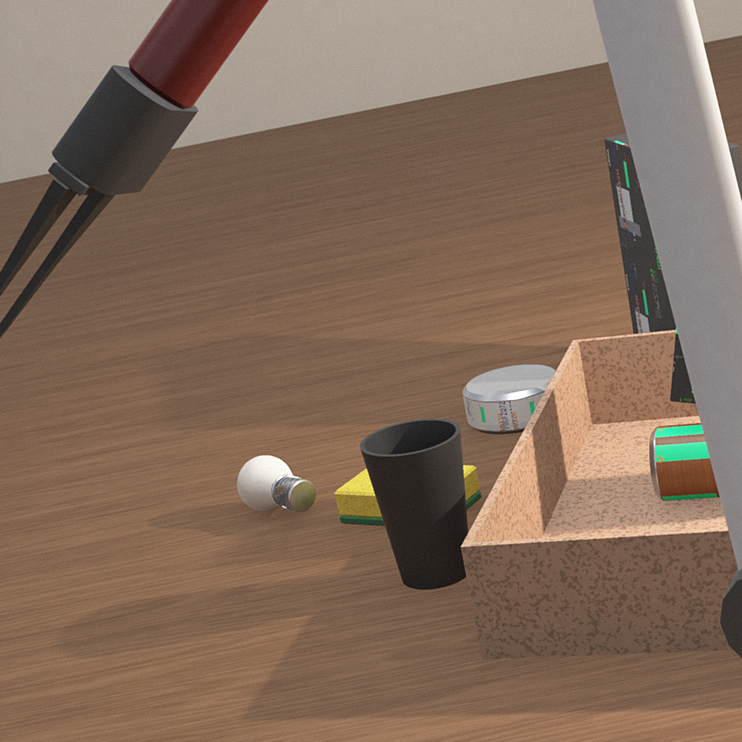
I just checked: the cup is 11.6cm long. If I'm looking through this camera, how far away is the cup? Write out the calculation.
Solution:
Real size = 11.6 cm (given)
Edges: (409, 420), (421, 589)
Size in pixels = √((421 − 409)² + (589 − 420)²) = 169 px
Focal length ≈ 1660 px
Depth = focal length × real size / size in pixels = 1660 × 11.6 / 169 = 113.9 cm
